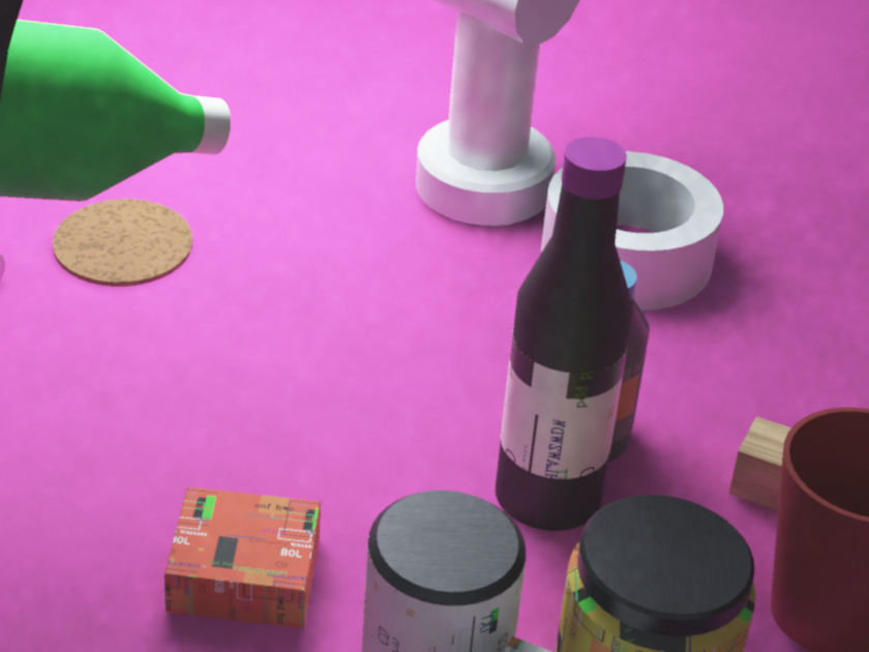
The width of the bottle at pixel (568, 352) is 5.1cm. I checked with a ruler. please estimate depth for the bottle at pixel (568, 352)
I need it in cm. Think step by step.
Actual span = 5.1 cm, as given
Endpoints: (514, 324), (627, 342)
Apparent span = sqrt((627 - 514)**2 + (342 - 324)**2) = 114 px
Focal length ~ 1810 px
Distance = focal length * actual span / apparent span = 1810 * 5.1 / 114 = 81.0 cm
